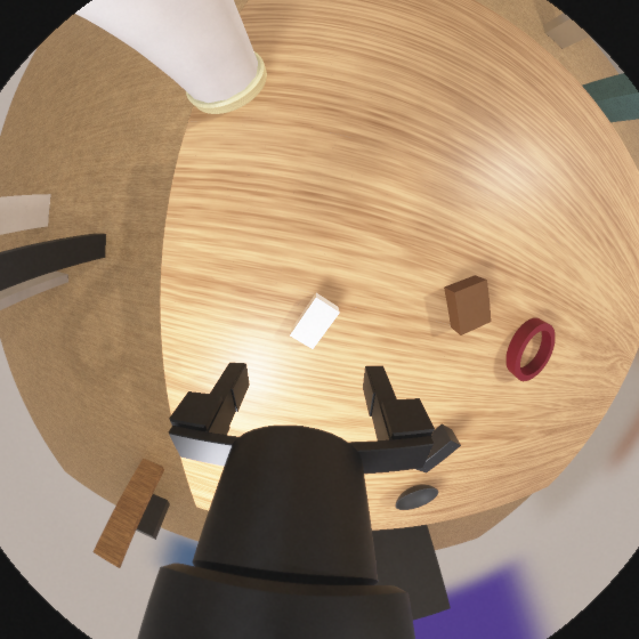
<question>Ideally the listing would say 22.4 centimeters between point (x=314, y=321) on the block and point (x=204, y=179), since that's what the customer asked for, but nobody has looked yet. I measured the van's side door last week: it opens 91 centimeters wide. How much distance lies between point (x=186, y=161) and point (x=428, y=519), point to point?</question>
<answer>roughly 92.1 centimeters</answer>
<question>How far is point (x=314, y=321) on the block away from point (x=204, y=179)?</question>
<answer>roughly 19.3 centimeters</answer>
